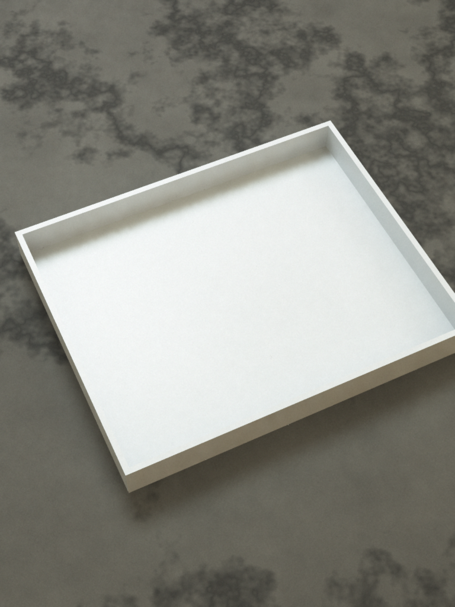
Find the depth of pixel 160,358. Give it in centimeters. I'd say 62.2 centimetres.
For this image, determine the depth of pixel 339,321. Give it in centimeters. Estimated at 63.8 centimetres.
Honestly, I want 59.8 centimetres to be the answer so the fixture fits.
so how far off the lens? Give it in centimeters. I'd say 63.8 centimetres.
